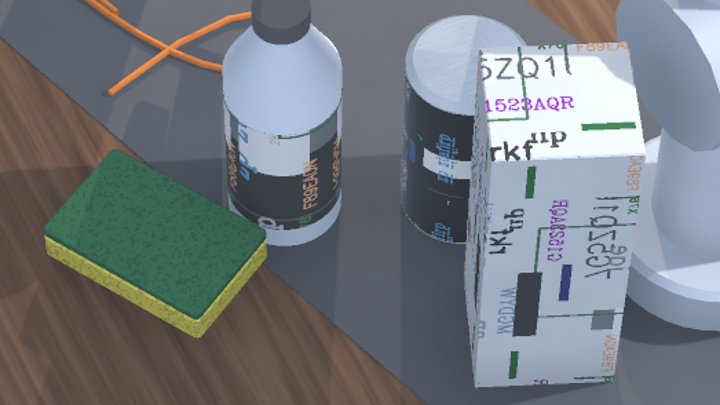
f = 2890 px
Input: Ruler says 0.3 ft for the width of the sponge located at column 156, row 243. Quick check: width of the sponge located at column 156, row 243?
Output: 0.3 ft
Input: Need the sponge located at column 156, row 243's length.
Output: 0.5 ft
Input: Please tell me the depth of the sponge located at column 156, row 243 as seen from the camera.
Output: 6.6 ft
